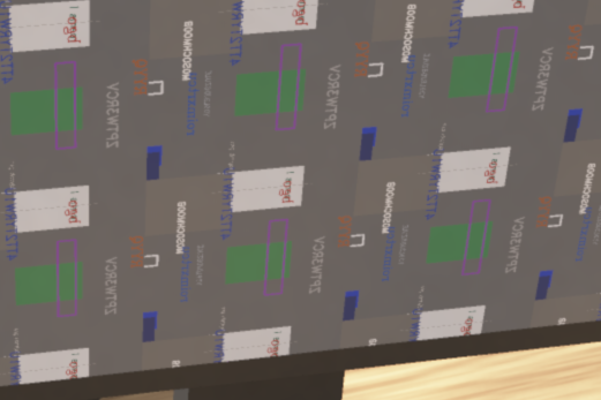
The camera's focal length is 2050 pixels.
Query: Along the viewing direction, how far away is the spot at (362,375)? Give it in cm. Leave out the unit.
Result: 89.3
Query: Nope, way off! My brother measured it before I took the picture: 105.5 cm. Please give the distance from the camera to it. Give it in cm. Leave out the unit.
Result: 105.5
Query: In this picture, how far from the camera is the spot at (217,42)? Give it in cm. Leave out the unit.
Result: 70.6
